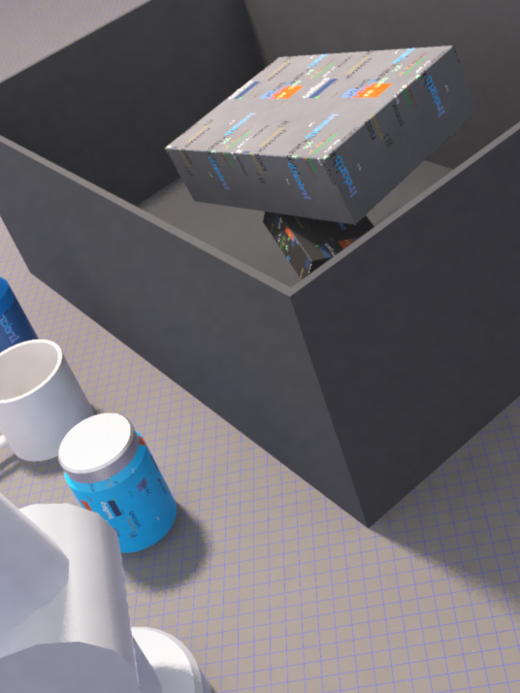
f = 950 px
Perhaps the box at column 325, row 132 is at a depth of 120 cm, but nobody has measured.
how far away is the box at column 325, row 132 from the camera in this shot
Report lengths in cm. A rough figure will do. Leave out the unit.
71

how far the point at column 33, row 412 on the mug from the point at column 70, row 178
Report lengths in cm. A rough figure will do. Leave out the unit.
21

